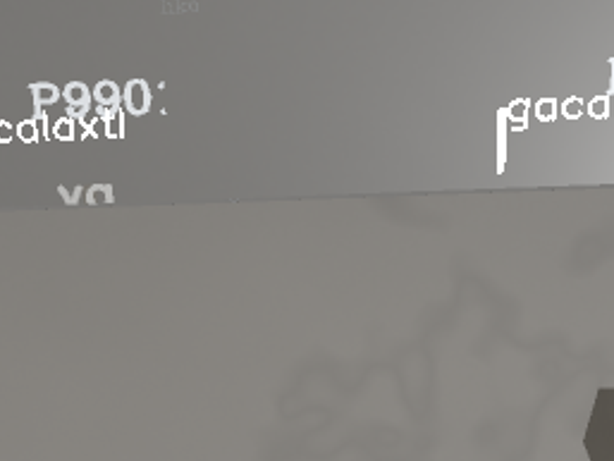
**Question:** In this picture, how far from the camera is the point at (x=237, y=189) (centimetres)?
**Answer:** 11.1 cm

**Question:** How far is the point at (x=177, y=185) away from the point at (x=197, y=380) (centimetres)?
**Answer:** 4.9 cm

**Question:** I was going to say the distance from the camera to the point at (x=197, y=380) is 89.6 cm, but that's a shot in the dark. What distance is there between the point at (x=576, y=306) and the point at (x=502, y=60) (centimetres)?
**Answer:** 5.4 cm

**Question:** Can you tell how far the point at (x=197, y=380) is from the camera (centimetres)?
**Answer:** 14.9 cm

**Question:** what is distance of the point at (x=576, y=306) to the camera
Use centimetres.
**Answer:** 14.9 cm

